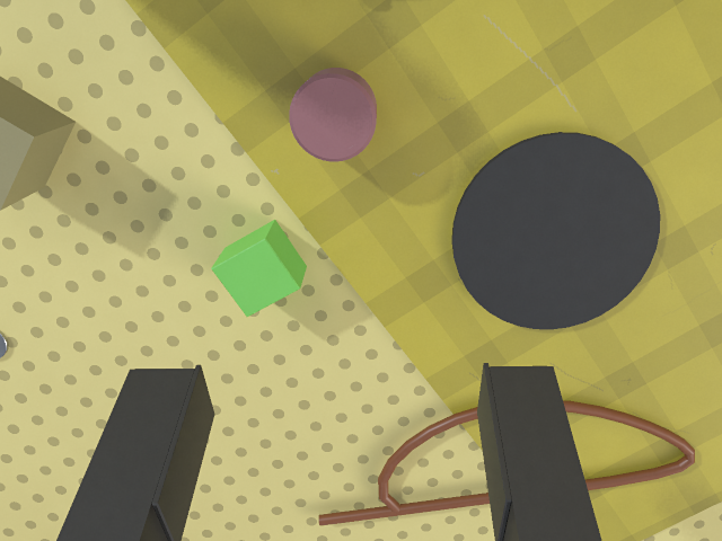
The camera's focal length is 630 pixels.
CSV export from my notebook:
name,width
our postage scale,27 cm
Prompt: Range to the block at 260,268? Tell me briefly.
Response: Maybe 26.5 cm.

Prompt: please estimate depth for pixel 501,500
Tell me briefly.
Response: That's 11 cm.

